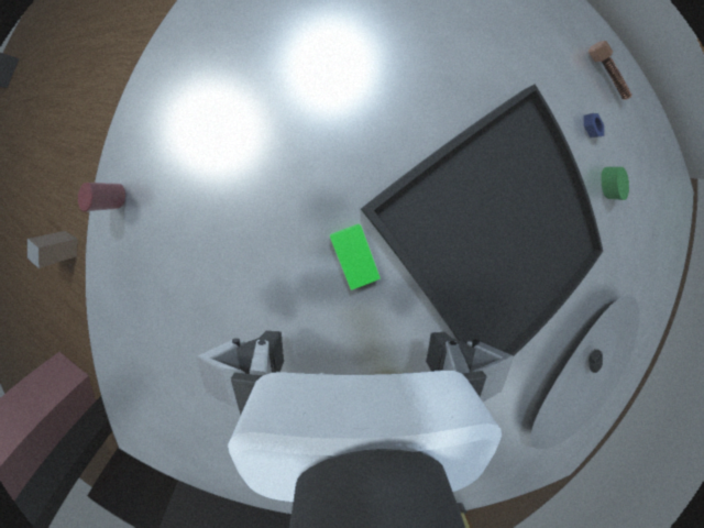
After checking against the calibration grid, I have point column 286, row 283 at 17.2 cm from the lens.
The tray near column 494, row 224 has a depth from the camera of 17.3 cm.
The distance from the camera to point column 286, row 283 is 17.2 cm.
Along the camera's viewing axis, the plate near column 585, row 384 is 24.4 cm out.
